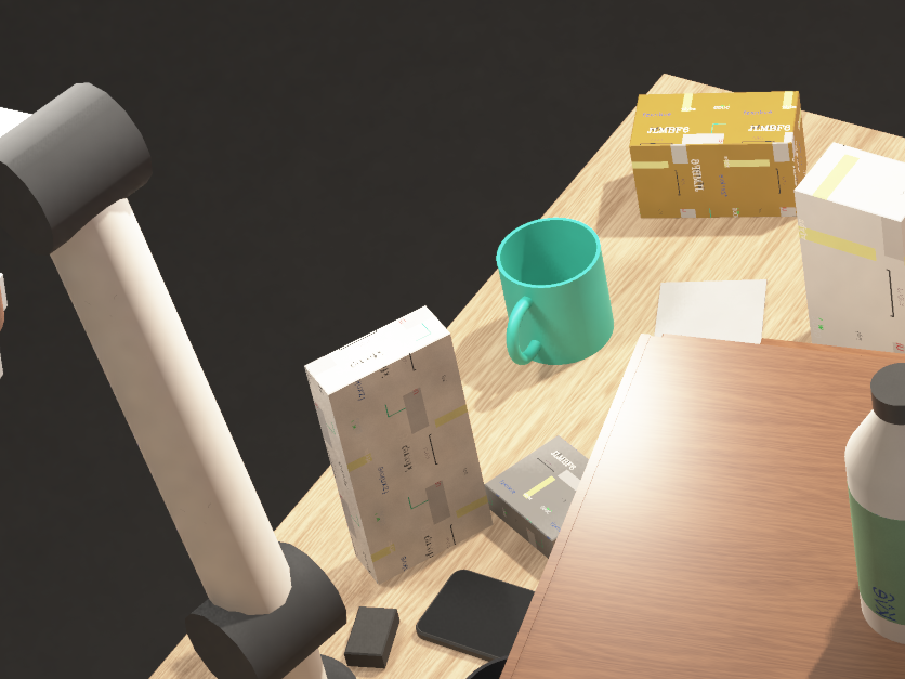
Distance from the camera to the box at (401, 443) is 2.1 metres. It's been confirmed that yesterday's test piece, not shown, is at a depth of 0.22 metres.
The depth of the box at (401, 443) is 2.1 metres.
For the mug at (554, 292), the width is 0.08 metres.
